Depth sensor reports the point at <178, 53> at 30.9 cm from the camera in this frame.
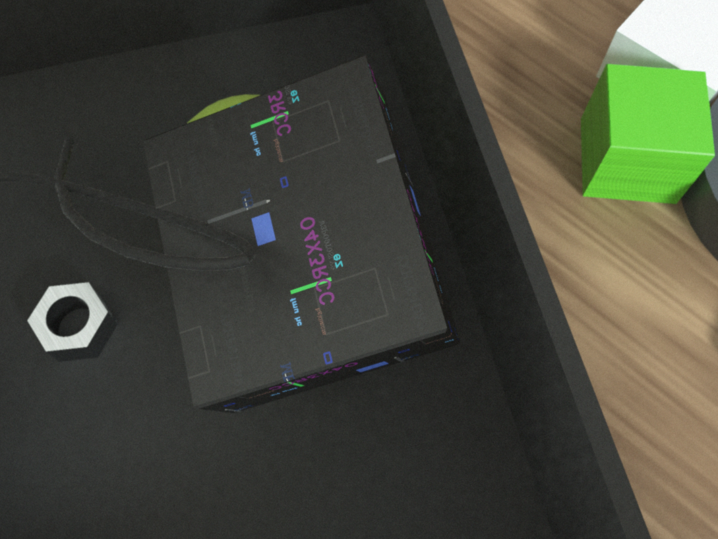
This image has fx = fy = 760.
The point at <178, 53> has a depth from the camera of 30.9 cm.
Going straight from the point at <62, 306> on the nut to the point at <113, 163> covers 6.1 cm.
